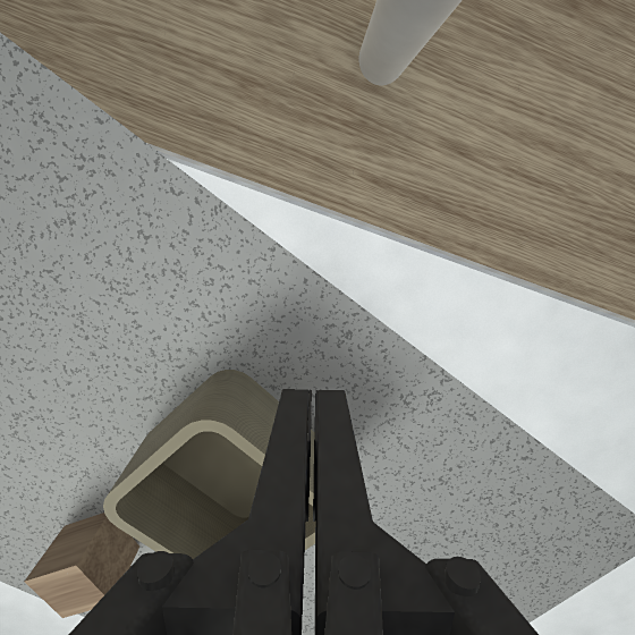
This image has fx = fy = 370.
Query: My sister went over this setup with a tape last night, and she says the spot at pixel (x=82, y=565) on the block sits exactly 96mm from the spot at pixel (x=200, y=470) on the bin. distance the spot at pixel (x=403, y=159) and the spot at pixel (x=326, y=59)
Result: Straight line: 236mm.
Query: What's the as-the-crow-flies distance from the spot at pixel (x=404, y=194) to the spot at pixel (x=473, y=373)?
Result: 626mm
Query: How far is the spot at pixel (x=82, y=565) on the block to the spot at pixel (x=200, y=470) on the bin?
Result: Using the given value, 96mm.
